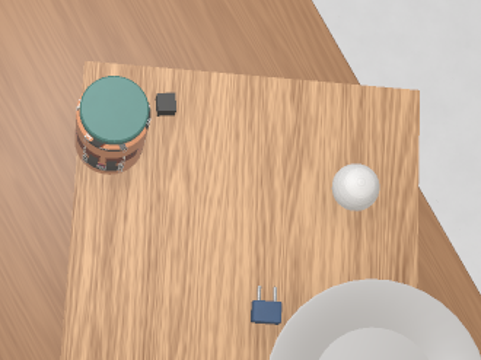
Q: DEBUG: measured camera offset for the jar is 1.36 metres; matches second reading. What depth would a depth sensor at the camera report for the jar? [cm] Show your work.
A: Distance ~ 136.0 cm (your figure)
So the depth is 136.0 cm.
